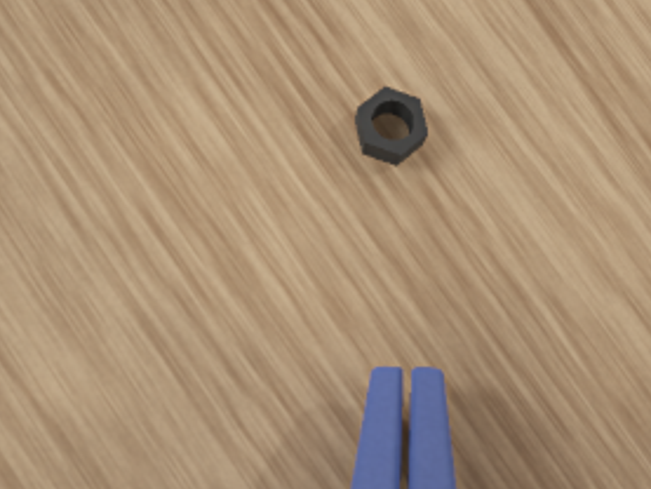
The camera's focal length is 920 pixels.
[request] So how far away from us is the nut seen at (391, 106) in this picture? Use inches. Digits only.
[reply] 5.5
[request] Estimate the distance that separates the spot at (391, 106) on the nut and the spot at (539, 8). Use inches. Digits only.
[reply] 1.3
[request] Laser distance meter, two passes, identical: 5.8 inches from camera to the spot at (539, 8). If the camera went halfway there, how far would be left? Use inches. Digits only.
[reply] 2.9
